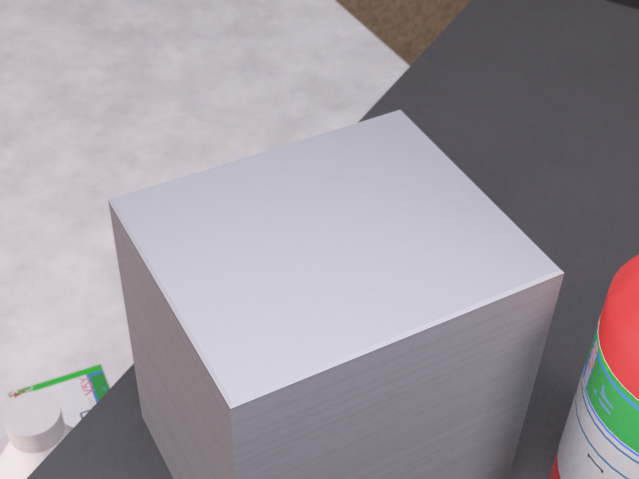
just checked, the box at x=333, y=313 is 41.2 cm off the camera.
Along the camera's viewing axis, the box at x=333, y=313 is 41.2 cm out.
